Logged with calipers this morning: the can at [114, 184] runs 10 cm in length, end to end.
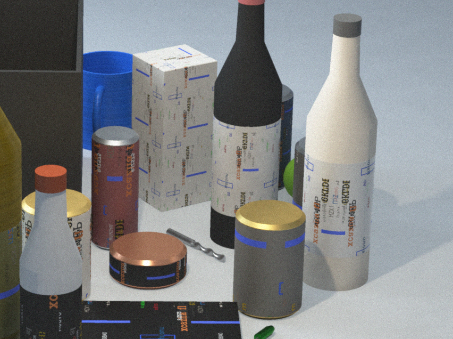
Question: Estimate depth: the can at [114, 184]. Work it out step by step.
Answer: Real span ≈ 10.0 cm (given)
Edge pixels: (114, 240), (115, 126)
Span in the image = √((115 − 114)² + (240 − 126)²) = 114 px
Focal length ≈ 2130 px
Depth = focal length × real span / span in the image = 2130 × 10.0 / 114 = 186.8 cm
